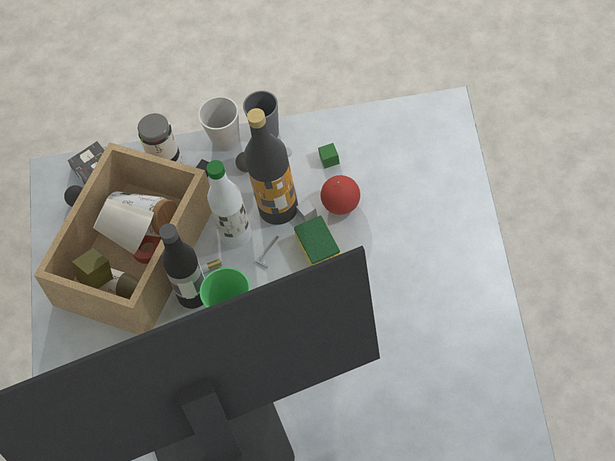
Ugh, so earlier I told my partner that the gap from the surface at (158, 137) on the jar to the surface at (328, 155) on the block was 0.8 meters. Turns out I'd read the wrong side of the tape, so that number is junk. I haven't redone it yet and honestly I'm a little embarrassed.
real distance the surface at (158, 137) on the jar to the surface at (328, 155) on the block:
0.32 meters
